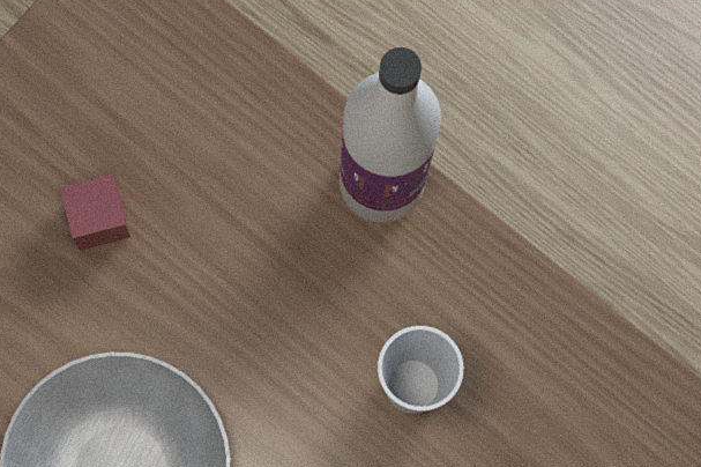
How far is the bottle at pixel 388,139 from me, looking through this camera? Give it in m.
Approx. 1.25 meters
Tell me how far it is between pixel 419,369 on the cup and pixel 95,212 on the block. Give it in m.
Approx. 0.31 meters
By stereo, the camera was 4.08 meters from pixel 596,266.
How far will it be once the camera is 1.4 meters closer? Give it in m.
2.68 meters
